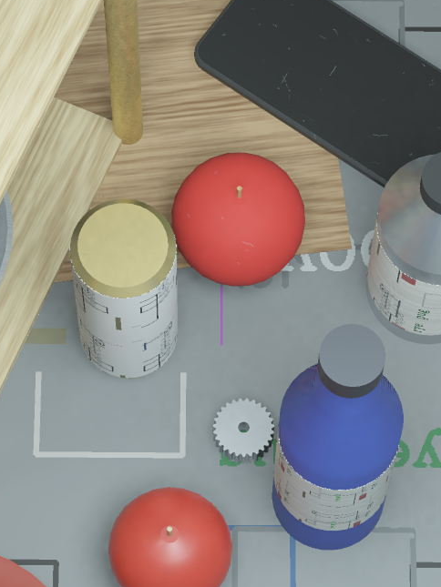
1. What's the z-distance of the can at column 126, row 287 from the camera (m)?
1.3 metres
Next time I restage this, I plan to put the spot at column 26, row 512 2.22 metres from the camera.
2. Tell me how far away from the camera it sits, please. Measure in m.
1.4 metres
